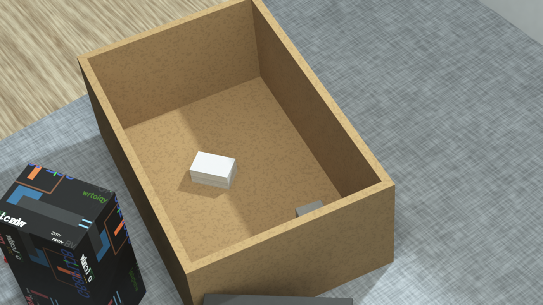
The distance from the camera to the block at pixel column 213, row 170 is 105.6 centimeters.
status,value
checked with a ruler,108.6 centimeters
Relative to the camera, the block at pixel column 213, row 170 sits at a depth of 108.6 centimeters.
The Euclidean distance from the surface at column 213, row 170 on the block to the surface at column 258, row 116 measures 10.5 centimeters.
